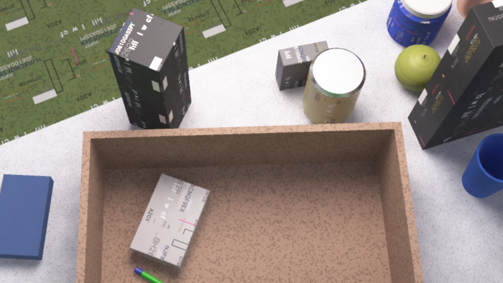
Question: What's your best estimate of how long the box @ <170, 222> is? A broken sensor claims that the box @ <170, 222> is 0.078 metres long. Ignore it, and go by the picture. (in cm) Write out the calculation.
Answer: Distance from the camera ≈ 95.0 cm
Edge pixels: (154, 260), (185, 182)
Span in the image = sqrt((185 - 154)^2 + (260 - 182)^2) = 84 px
Focal length ≈ 720 px
True span = distance from the camera * span in the image / focal length = 95.0 * 84 / 720 = 11.1 cm
